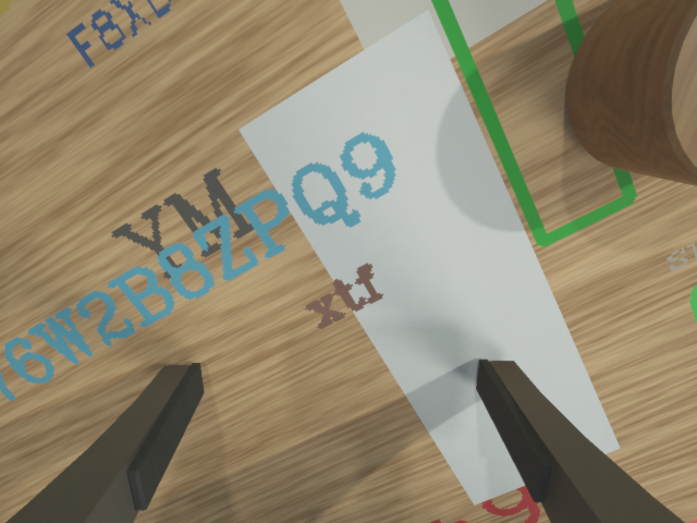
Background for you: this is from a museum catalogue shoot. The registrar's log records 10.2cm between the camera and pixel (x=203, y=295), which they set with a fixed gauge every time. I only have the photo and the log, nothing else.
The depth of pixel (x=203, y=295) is 10.2cm.
